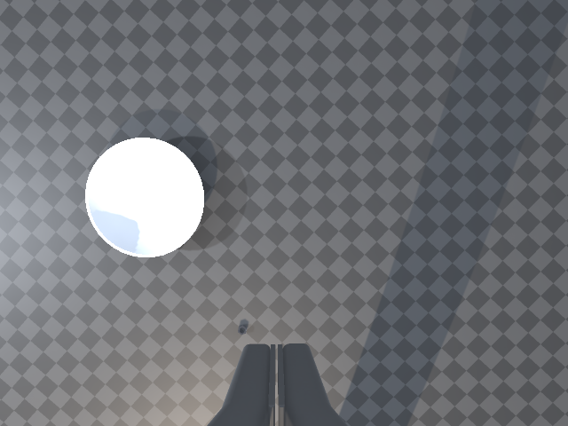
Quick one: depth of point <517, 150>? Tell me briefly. Seen from the camera, point <517, 150> lies at a depth of 34.7 centimeters.
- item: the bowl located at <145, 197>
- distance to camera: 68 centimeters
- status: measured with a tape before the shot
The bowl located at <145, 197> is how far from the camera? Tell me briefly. Along the camera's viewing axis, the bowl located at <145, 197> is 68 centimeters out.
